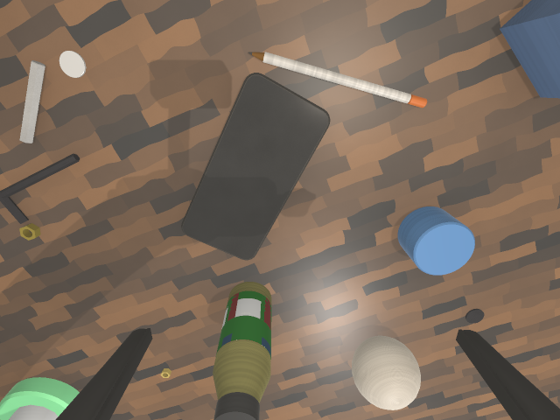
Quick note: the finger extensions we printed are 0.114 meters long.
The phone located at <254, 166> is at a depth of 0.245 meters.
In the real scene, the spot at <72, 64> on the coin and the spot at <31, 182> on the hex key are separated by 0.106 meters, point to point.
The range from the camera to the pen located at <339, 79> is 0.222 meters.
